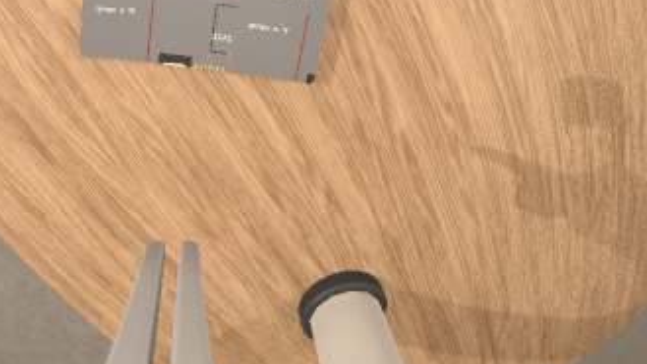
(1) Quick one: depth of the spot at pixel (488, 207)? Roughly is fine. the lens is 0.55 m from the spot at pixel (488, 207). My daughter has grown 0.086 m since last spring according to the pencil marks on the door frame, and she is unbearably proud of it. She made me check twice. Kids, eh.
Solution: 0.55 m.
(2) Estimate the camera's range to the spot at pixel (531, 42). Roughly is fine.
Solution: About 0.45 m.
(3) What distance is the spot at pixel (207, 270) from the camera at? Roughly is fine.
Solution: About 0.49 m.
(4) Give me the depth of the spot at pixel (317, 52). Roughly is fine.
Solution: About 0.37 m.
